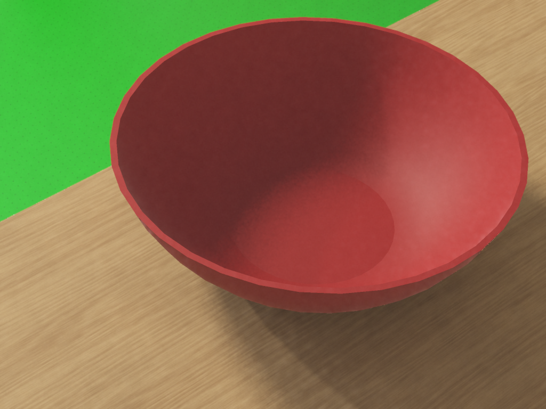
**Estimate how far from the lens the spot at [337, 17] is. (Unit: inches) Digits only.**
78.2

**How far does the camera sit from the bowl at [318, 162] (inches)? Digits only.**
23.5

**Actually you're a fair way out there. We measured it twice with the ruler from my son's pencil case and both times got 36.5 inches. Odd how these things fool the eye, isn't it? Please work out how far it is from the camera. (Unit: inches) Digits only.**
36.5

